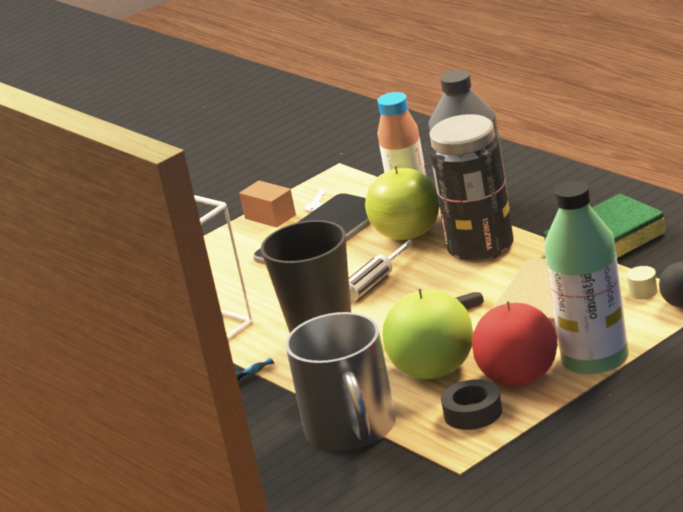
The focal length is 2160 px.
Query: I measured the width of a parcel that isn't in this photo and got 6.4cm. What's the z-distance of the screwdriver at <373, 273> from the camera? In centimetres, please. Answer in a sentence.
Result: The camera is separated from the screwdriver at <373, 273> by 215cm.
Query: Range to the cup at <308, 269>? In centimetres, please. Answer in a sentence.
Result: The depth of the cup at <308, 269> is 199cm.
